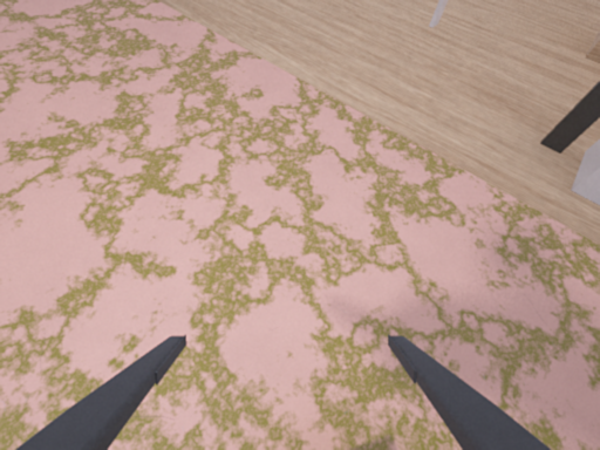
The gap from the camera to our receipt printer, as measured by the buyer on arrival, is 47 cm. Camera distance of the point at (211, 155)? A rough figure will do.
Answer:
About 40 cm.
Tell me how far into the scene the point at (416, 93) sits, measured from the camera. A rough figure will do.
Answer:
About 175 cm.
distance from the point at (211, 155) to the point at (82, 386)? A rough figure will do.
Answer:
About 28 cm.
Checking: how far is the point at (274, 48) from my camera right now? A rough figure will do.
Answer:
About 188 cm.
